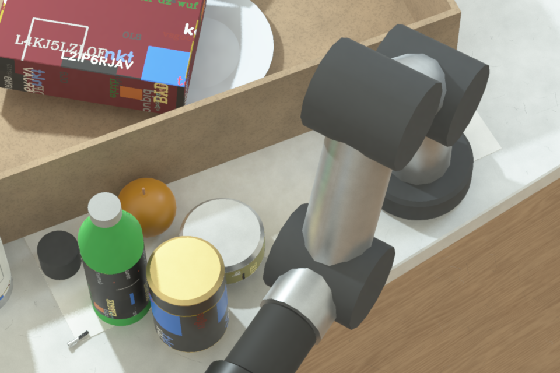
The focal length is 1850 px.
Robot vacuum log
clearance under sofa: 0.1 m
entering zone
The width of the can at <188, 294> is 0.07 m.
